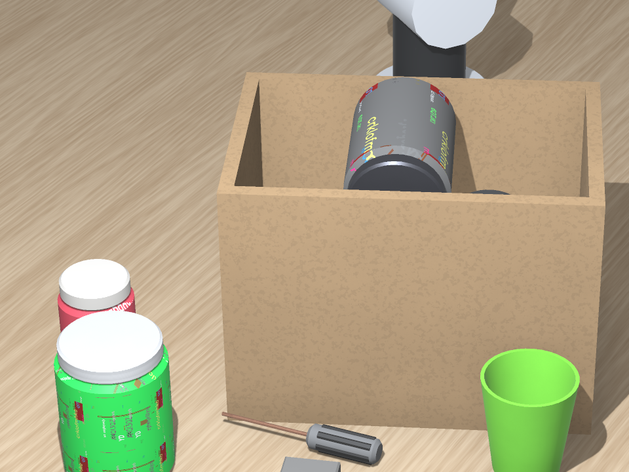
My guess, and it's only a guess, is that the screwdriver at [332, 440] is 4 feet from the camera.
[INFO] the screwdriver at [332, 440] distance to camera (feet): 6
